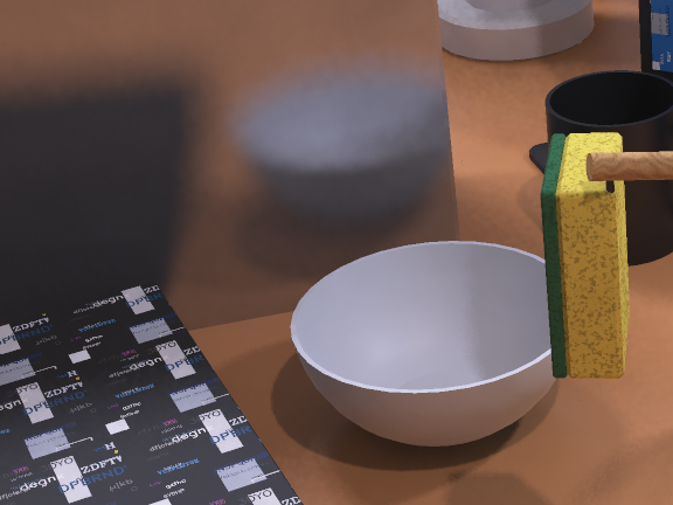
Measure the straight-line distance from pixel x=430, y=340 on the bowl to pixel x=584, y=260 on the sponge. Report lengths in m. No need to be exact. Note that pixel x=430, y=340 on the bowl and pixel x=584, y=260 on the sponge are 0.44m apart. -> 0.44
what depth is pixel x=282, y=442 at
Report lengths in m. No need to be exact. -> 1.29
